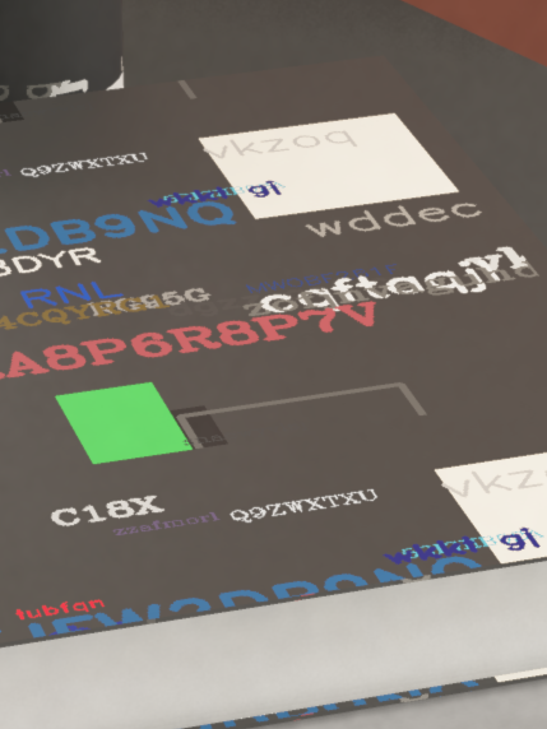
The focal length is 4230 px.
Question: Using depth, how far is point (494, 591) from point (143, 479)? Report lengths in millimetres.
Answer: ~71 mm

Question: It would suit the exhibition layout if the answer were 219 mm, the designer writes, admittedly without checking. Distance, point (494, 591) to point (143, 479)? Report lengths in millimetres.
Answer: Around 71 mm, point to point.

